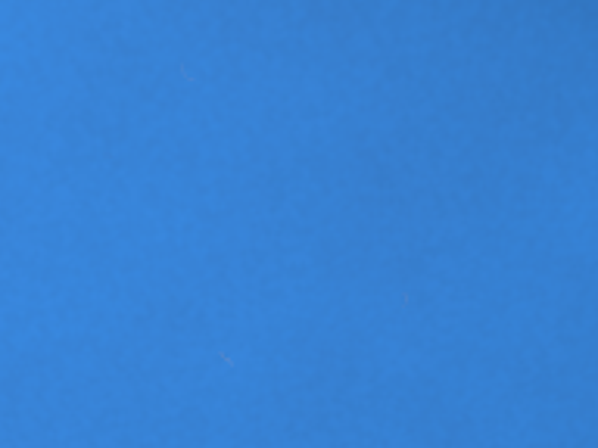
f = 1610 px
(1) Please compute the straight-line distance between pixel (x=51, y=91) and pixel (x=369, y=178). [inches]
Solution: 0.9
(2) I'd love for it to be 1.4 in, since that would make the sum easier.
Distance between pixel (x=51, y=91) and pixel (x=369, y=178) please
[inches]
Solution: 0.9
